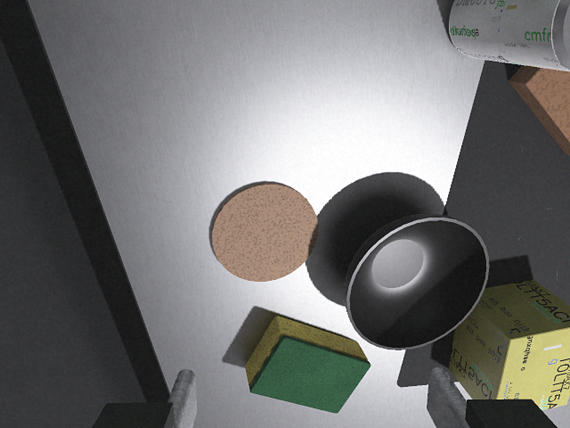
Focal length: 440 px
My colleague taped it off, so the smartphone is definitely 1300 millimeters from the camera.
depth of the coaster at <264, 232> 411 millimeters.
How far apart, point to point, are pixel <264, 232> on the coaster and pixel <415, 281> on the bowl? 181 millimeters.
